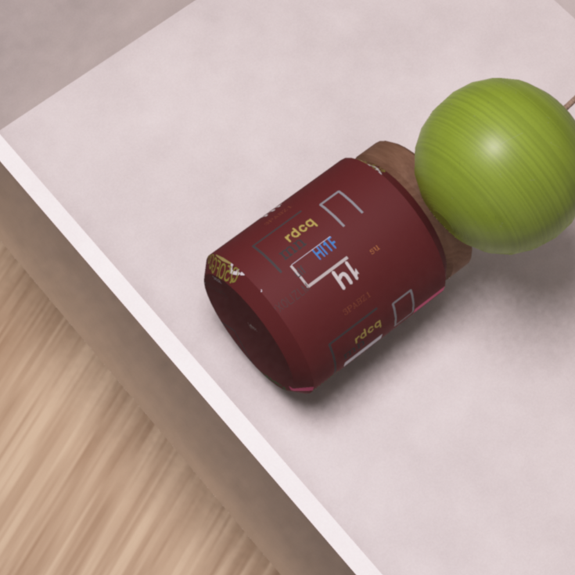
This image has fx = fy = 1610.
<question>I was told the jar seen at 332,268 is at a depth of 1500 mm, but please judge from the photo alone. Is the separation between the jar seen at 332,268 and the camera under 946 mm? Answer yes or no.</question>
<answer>yes</answer>
